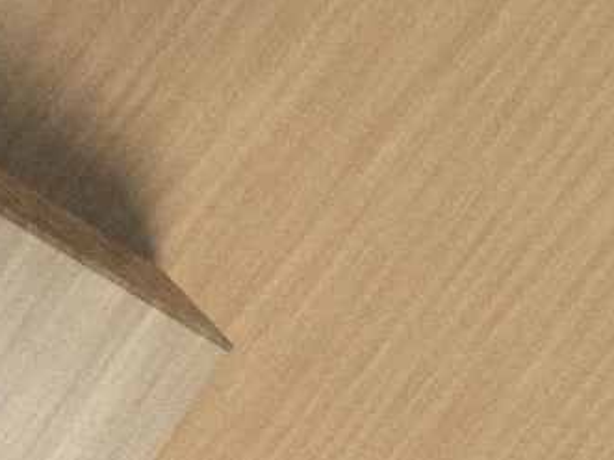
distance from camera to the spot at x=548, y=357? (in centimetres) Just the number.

26.3

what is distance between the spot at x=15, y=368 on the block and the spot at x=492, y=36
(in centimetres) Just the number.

12.5

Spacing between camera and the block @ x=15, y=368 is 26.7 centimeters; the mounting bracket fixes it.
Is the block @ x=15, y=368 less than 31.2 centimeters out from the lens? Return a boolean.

true

